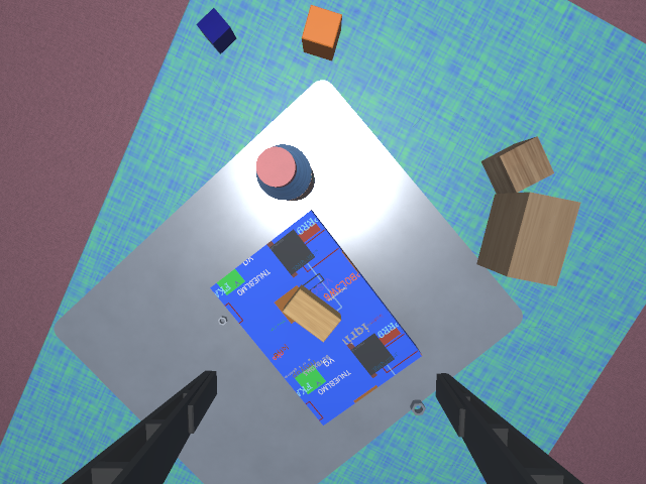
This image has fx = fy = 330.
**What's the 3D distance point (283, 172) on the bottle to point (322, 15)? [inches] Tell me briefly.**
About 8.2 in, straight-line.

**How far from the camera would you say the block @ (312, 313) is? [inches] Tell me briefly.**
Roughly 14.3 in from the viewpoint.

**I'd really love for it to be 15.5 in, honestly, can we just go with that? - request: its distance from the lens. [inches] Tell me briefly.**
14.3 in from the camera.

